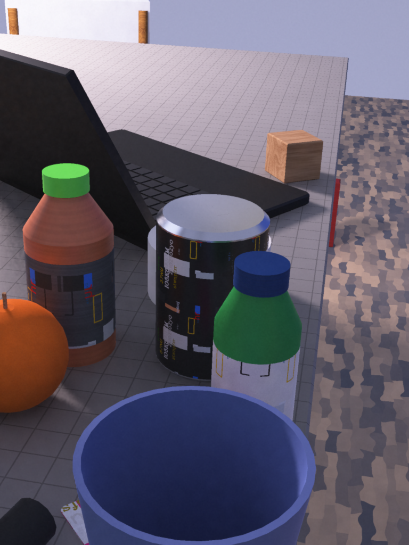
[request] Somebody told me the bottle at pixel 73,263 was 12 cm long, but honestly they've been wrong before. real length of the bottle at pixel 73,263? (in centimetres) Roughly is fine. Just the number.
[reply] 14
